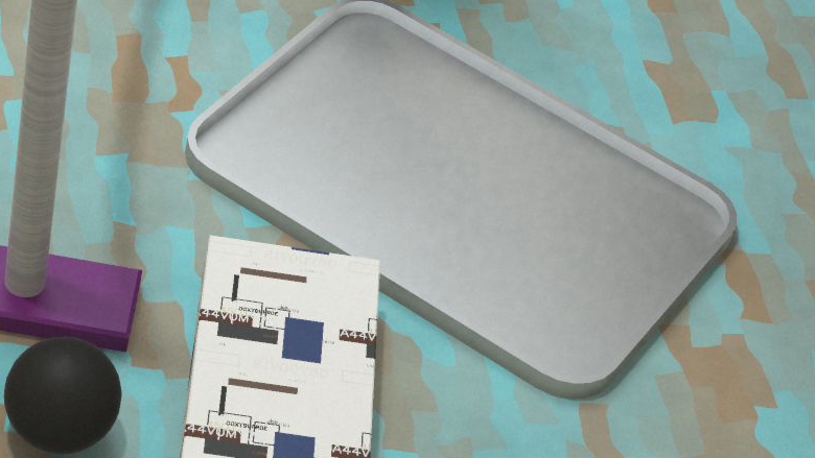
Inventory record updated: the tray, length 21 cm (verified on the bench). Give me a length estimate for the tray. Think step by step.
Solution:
Real size = 21.0 cm (as stated)
There's nothing to calculate: the length is 21.0 cm.
